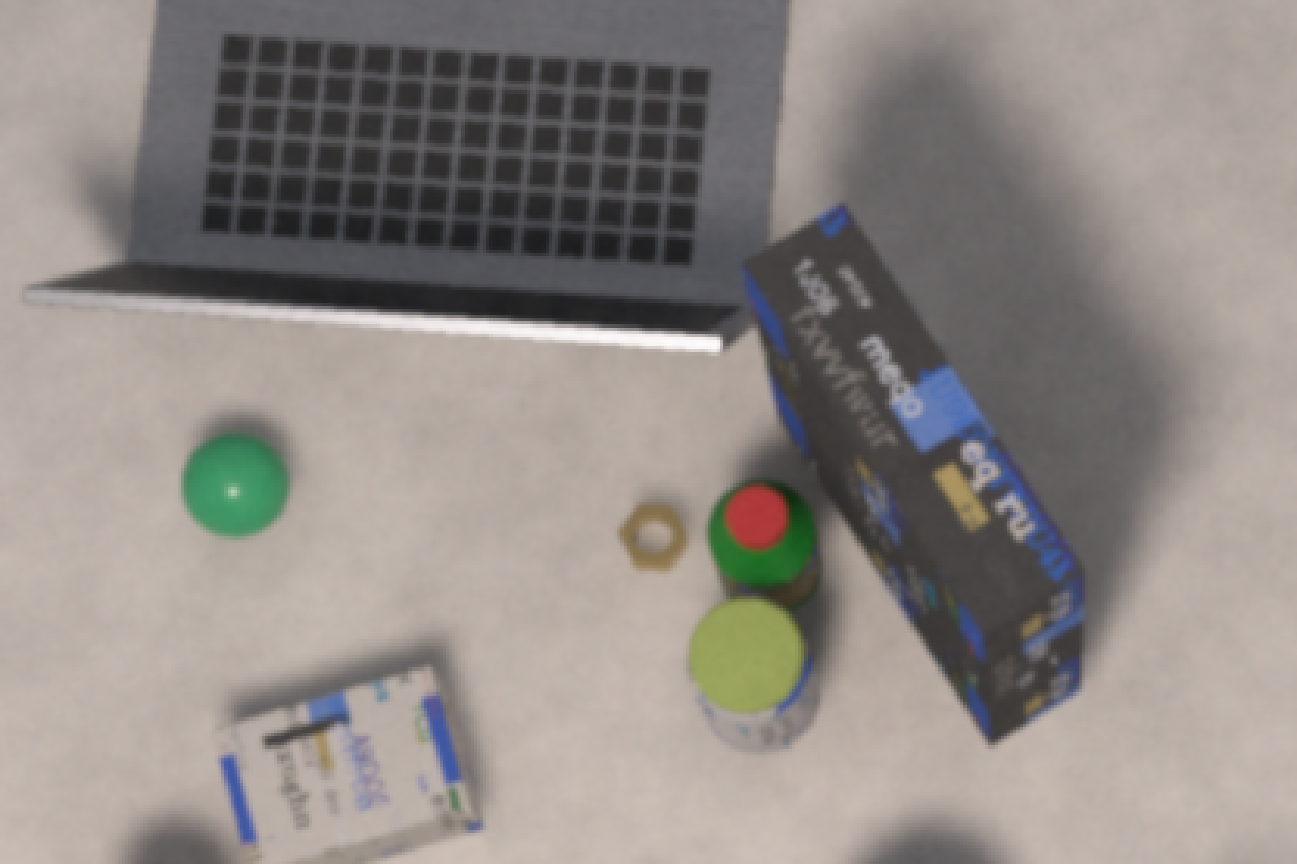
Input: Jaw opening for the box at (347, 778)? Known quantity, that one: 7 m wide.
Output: That 7 m doesn't fit this picture. I'd estimate 0.12 m.
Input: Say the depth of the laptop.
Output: 2.39 m.
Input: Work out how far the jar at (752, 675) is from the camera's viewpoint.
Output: 2.22 m.
